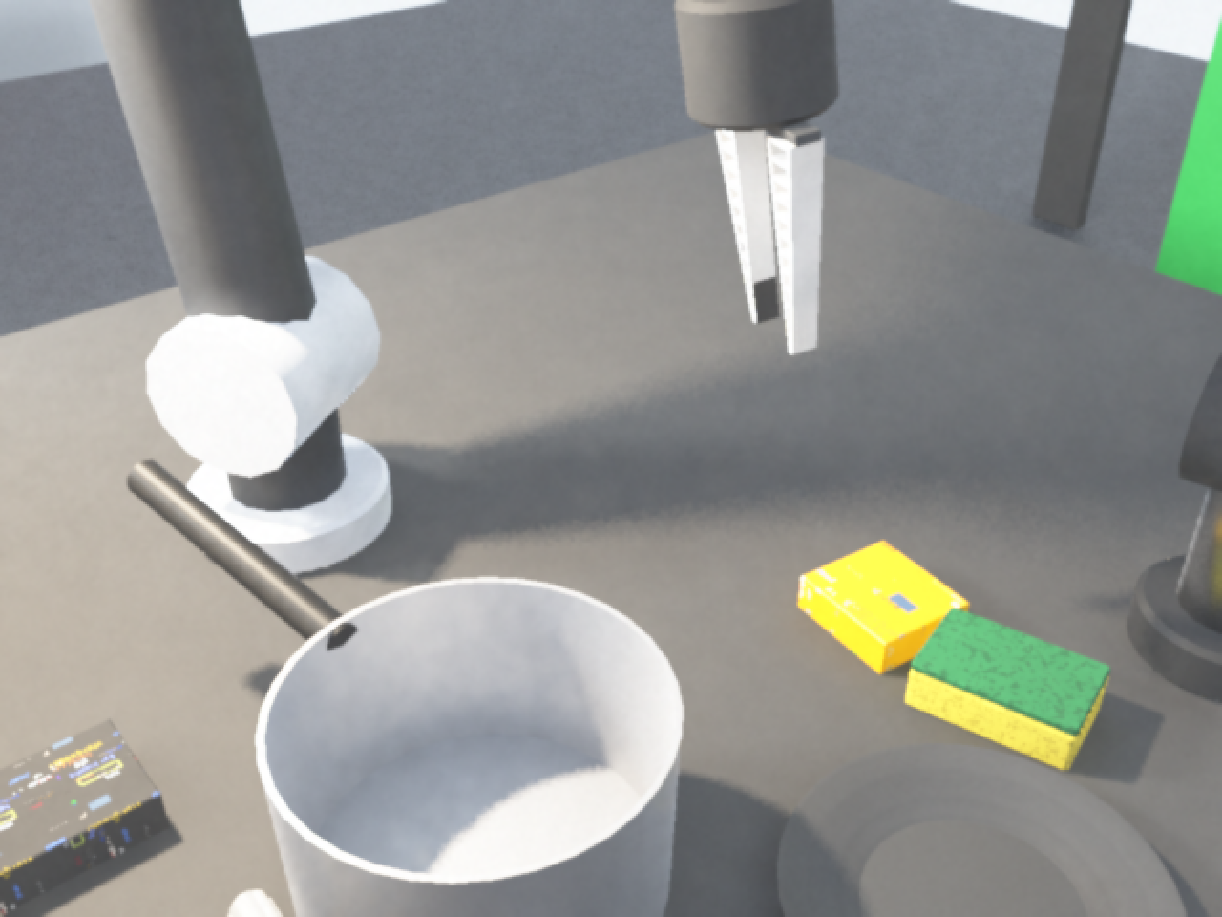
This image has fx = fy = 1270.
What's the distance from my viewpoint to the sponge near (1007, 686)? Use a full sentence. Seen from the camera, the sponge near (1007, 686) lies at a depth of 73.6cm.
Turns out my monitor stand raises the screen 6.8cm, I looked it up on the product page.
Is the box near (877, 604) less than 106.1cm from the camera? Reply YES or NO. YES
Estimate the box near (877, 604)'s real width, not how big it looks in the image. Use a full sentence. The physical width of the box near (877, 604) comes out to 8cm.
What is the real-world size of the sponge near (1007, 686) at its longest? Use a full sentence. The longest visible dimension of the sponge near (1007, 686) is 10.1cm.
